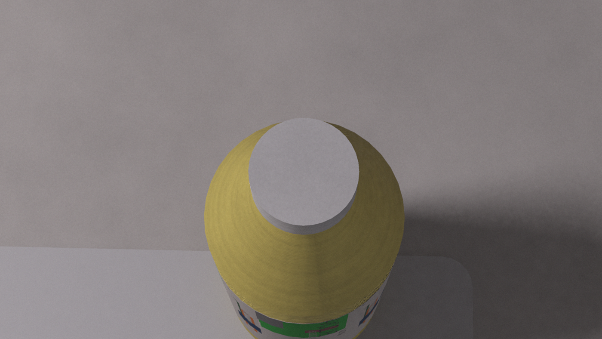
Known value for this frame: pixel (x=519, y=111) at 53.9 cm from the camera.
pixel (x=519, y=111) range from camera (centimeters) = 53.9
